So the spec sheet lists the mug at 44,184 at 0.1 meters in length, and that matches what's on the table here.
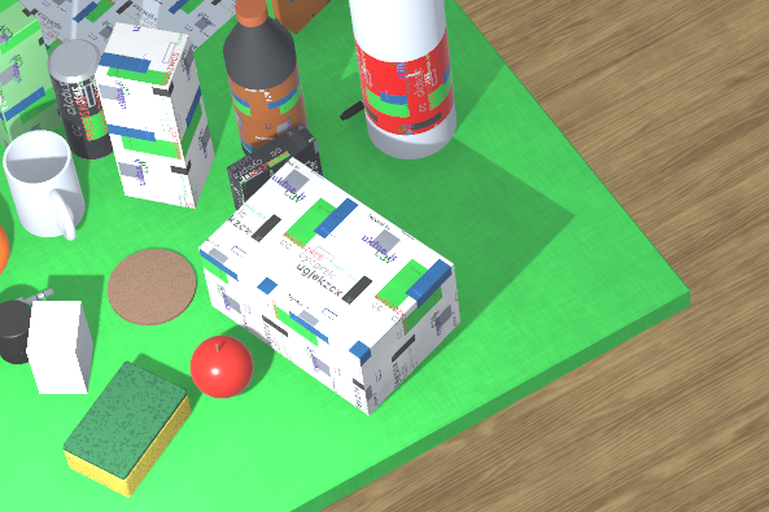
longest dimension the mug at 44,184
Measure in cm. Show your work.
Physical size = 10.0 cm (your figure)
No estimate is needed, so the answer is 10.0 cm.
